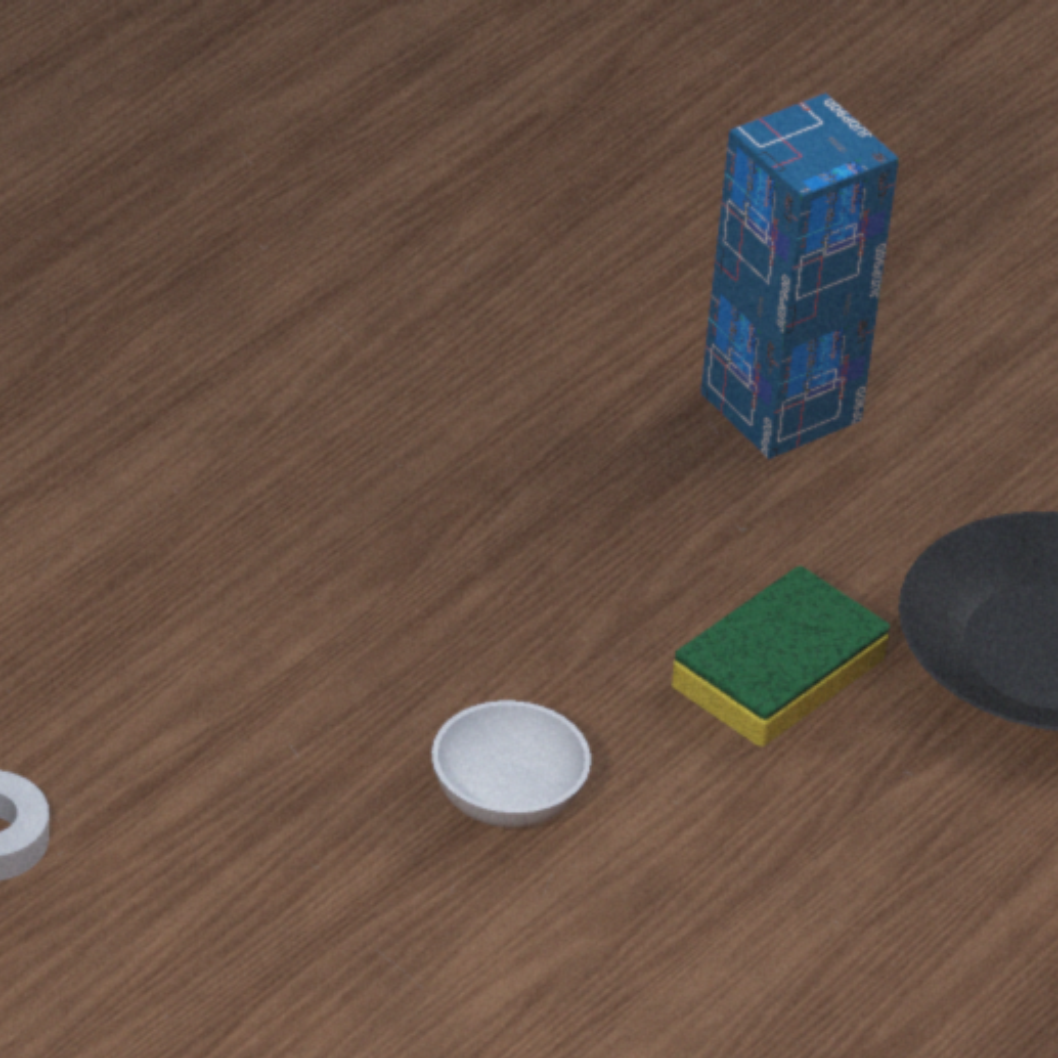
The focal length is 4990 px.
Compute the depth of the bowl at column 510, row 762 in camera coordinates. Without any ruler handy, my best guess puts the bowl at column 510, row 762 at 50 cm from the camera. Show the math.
Real size ≈ 8.3 cm
Edge pixels: (434, 765), (588, 765)
Size in pixels = 588 − 434 = 154 px
Distance from the camera = focal length × real size / size in pixels = 4990 × 8.3 / 154 = 268.9 cm
